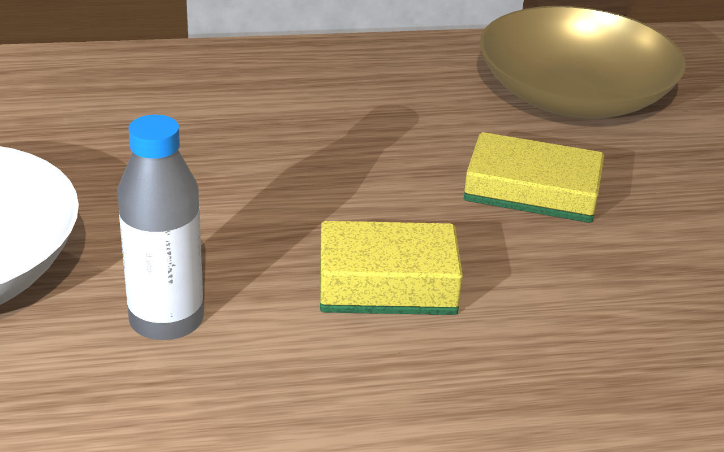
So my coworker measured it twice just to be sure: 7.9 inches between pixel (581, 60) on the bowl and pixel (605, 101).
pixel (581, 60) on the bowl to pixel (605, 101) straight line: 7.9 inches.
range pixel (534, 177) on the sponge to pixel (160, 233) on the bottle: 17.2 inches.
